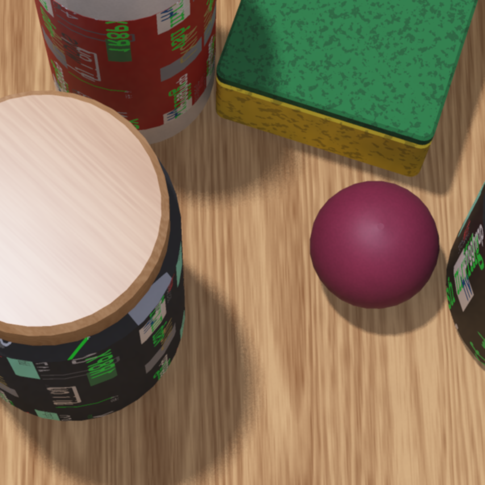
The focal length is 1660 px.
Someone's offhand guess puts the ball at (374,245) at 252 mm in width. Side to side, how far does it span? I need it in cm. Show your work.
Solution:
Distance from the camera: about 50.6 cm
Opposite edges: (309, 244), (439, 244)
Apparent size = 439 - 309 = 130 px
Actual size = distance from the camera * apparent size / focal length = 50.6 * 130 / 1660 = 4.0 cm
